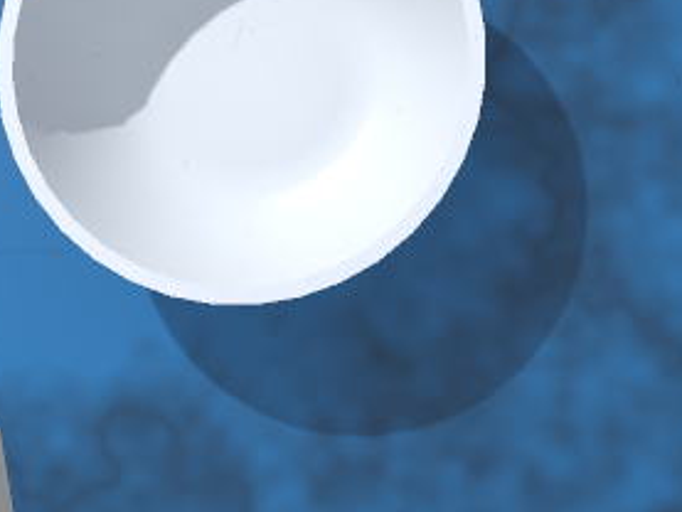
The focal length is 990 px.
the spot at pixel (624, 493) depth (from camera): 198 millimetres
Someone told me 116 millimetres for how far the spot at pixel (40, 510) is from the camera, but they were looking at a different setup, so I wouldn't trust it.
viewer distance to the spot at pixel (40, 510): 206 millimetres
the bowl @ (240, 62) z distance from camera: 201 millimetres
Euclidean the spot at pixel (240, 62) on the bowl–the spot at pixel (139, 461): 84 millimetres
